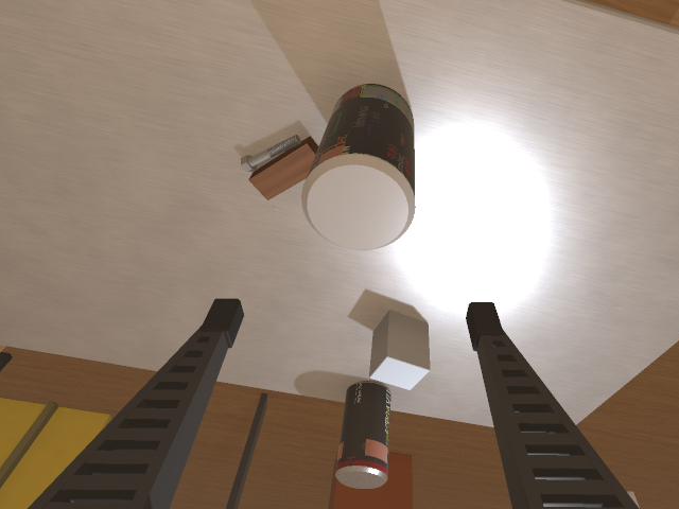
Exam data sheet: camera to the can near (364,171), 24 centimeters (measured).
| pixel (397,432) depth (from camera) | 275 centimeters |
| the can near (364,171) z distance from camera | 24 centimeters |
